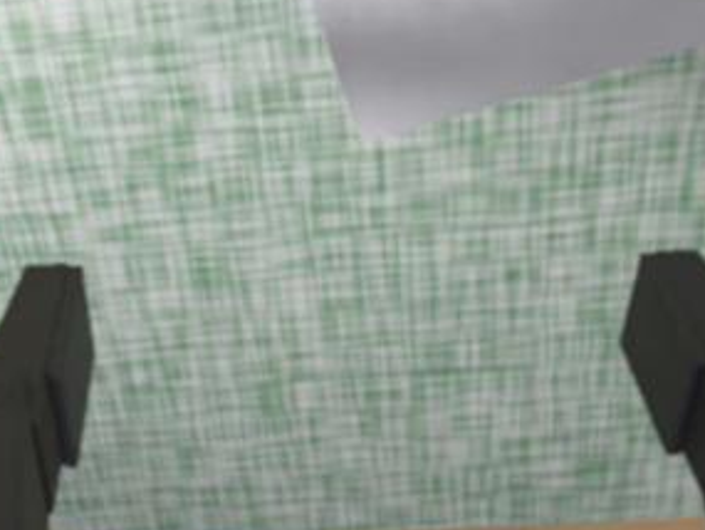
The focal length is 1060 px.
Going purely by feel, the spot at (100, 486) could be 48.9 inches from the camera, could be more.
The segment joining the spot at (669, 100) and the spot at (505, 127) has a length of 1.8 inches.
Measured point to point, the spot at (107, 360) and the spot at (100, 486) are 2.2 inches apart.
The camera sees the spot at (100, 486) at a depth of 14.9 inches.
